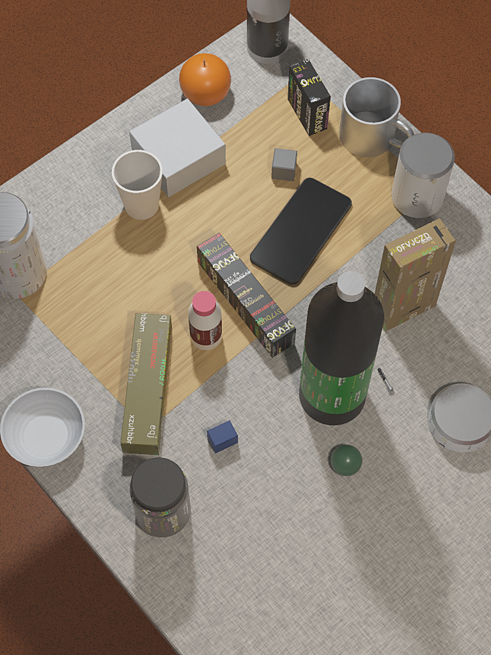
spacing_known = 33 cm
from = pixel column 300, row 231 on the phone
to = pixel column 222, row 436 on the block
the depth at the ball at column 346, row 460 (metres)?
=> Depth: 1.56 m.
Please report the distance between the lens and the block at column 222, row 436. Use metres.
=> It's 1.58 m away.
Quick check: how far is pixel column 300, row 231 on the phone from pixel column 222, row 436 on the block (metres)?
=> The stated value is 0.33 m.
